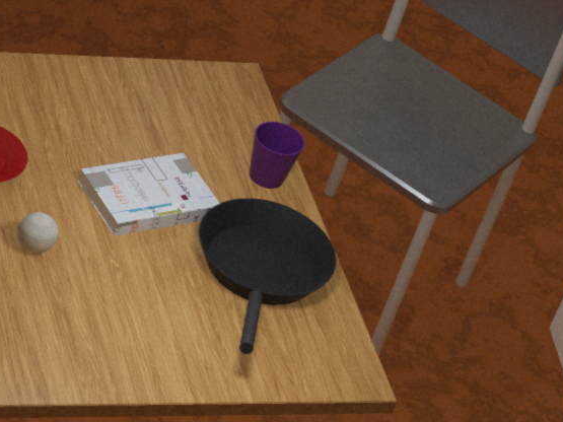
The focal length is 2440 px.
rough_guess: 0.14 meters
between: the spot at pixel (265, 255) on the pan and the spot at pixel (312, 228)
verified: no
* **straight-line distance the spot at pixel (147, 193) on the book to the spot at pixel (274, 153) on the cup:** 0.24 meters
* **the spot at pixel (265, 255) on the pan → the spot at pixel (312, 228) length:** 0.1 meters
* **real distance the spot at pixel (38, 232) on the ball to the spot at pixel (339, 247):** 1.67 meters
